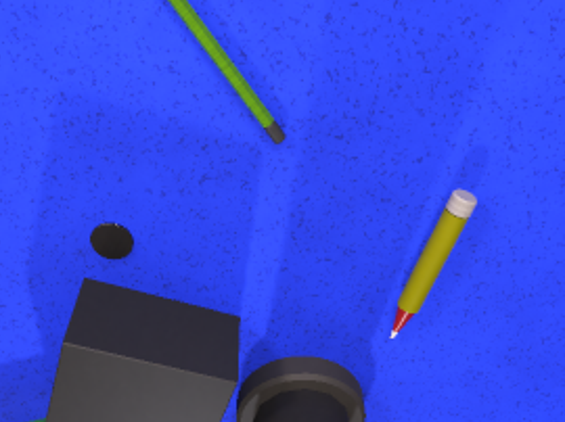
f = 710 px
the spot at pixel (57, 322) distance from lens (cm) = 45.3
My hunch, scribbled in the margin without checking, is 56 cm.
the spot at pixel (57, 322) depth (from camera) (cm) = 45.3
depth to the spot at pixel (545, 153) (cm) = 40
